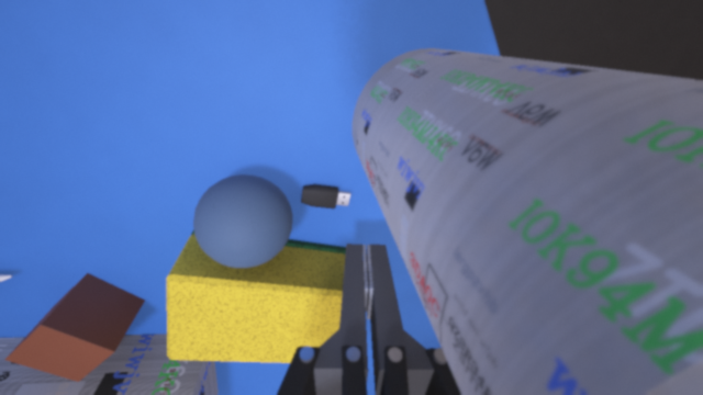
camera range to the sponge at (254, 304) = 136 mm
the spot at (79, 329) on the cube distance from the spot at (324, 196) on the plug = 137 mm
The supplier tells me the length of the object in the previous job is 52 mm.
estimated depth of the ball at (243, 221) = 112 mm
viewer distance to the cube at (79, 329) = 141 mm
